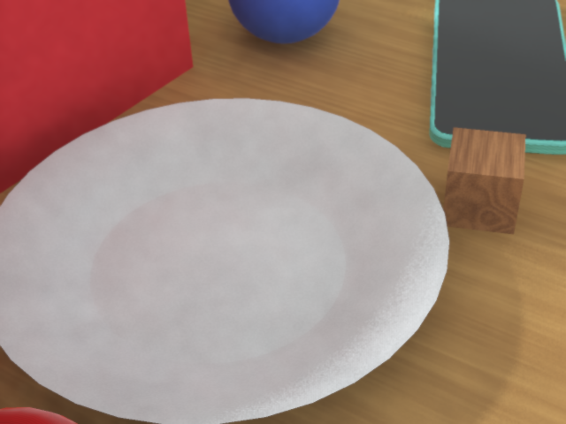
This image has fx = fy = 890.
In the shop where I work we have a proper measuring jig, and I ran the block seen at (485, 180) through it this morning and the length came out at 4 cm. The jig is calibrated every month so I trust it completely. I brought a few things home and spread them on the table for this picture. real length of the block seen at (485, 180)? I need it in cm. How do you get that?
Physical span = 4.0 cm (given)
No estimate is needed, so the answer is 4.0 cm.
